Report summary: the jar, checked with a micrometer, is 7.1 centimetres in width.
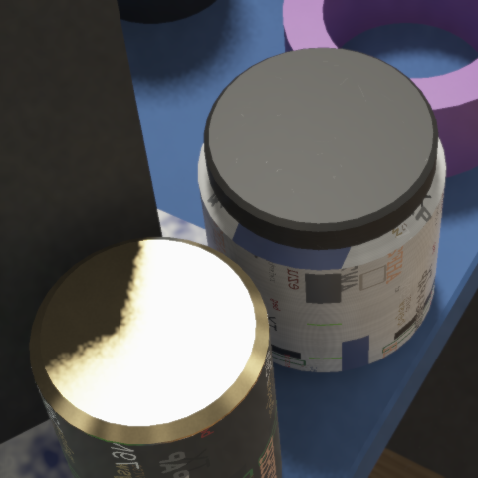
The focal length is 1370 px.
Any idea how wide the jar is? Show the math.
True span ~ 7.1 cm, as given
No estimate is needed, so the answer is 7.1 cm.
